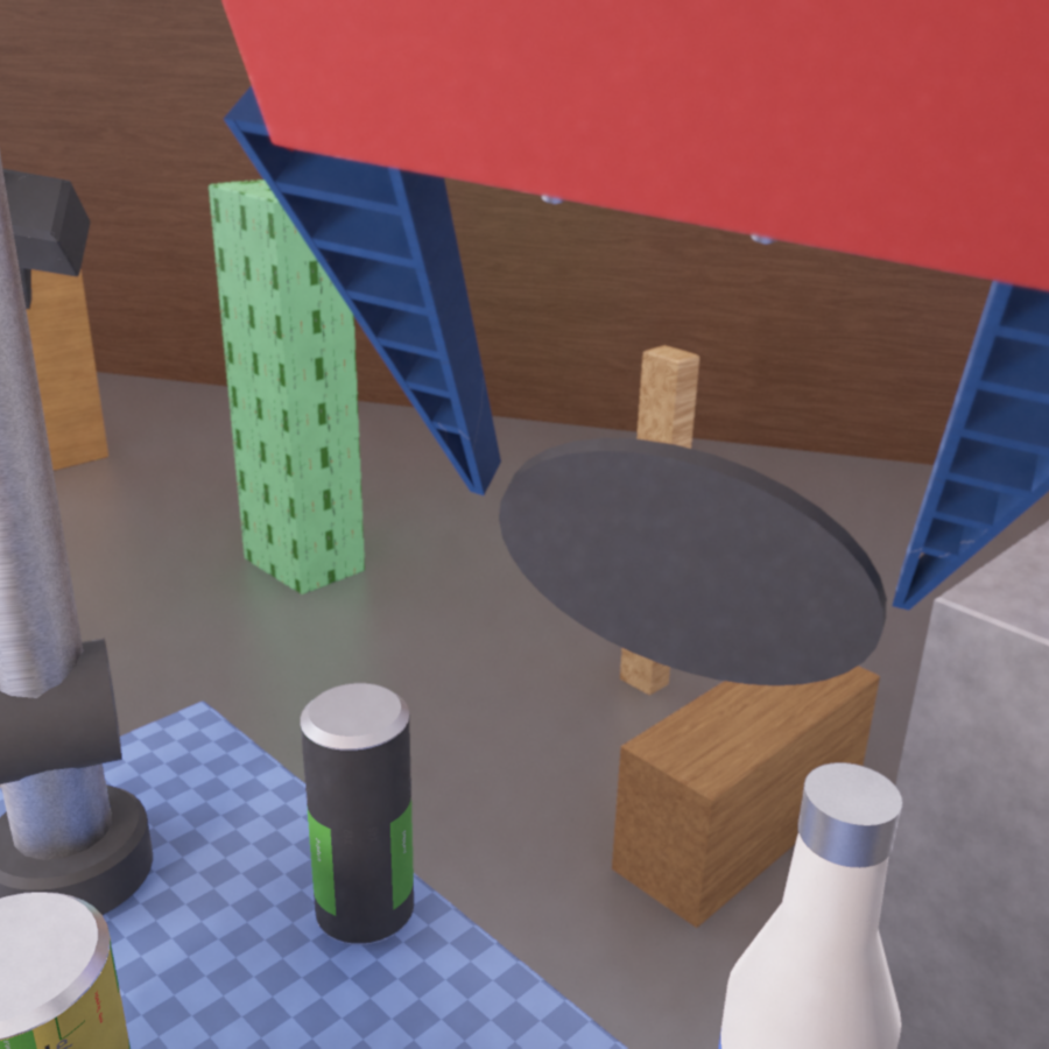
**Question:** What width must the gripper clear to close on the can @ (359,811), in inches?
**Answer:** Approx. 2 inches

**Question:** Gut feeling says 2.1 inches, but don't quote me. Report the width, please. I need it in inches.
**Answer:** Approx. 2 inches

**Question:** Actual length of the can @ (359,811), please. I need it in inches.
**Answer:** Approx. 5.5 inches

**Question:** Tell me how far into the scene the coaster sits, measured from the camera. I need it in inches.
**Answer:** Approx. 10.9 inches

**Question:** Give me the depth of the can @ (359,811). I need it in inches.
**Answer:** Approx. 21.2 inches

